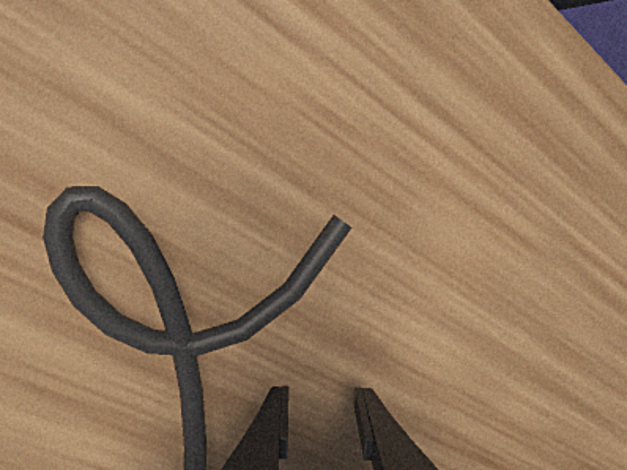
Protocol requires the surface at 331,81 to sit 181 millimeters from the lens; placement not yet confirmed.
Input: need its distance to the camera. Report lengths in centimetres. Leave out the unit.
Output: 13
